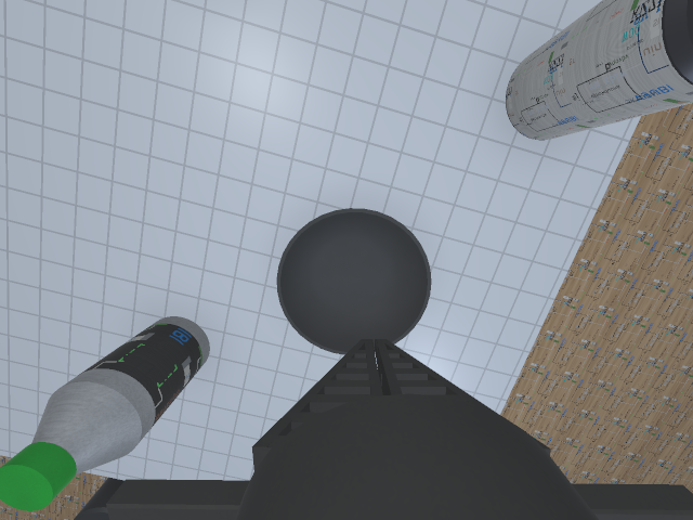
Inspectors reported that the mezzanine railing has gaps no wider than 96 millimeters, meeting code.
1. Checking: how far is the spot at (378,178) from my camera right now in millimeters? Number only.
239
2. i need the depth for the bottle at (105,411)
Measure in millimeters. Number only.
171
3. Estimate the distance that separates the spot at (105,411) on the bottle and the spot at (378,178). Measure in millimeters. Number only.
245
